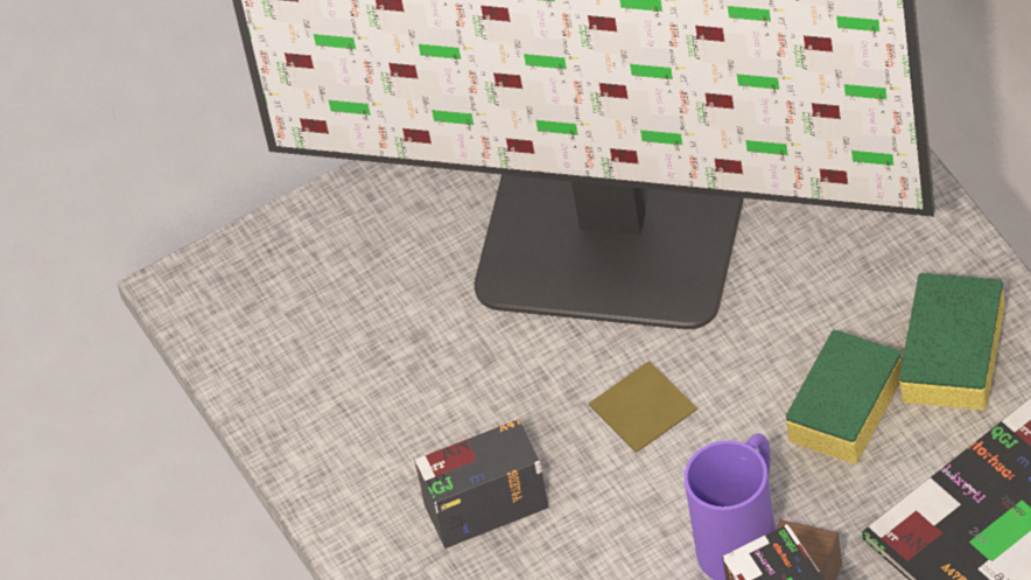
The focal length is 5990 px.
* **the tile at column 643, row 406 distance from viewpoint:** 5.2 m
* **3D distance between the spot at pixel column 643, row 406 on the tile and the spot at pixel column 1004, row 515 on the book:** 0.34 m
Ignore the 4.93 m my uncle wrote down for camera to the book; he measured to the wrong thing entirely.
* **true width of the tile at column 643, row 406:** 0.07 m
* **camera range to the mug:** 5.1 m
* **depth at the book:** 5.1 m
